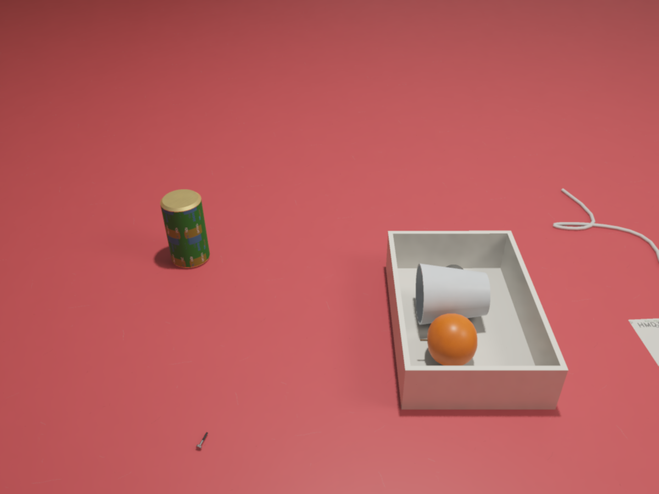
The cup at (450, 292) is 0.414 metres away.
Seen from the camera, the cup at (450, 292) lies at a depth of 0.414 metres.
